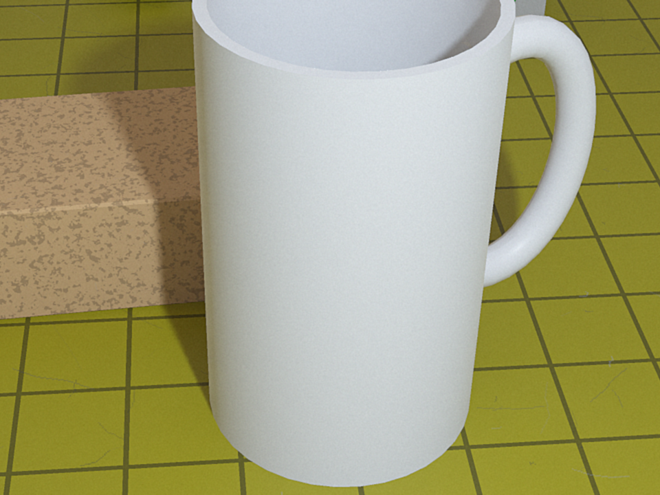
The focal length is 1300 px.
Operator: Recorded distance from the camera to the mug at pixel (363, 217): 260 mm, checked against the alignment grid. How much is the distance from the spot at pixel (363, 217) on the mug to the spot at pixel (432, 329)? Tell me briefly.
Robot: Straight line: 38 mm.
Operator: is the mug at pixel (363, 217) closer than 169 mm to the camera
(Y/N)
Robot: N
